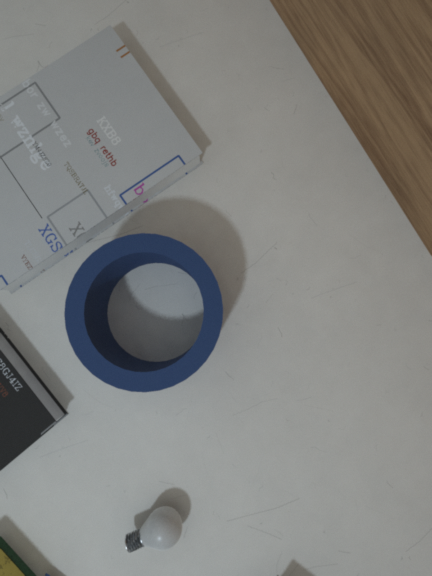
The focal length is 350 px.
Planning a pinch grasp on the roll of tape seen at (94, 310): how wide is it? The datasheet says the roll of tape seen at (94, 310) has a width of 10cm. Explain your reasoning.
Actual size = 10.0 cm, as given
There's nothing to calculate: the width is 10.0 cm.
